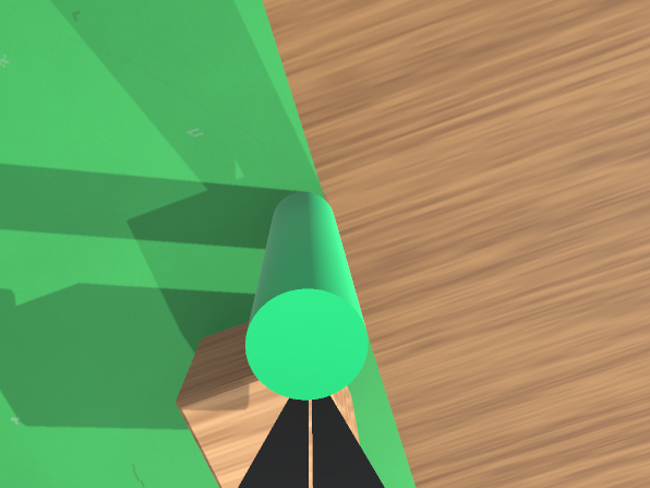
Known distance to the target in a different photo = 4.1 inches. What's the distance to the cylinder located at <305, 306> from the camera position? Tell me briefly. It's about 3.2 inches away.
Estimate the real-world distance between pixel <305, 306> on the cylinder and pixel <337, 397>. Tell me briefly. Somewhere around 2.8 inches.
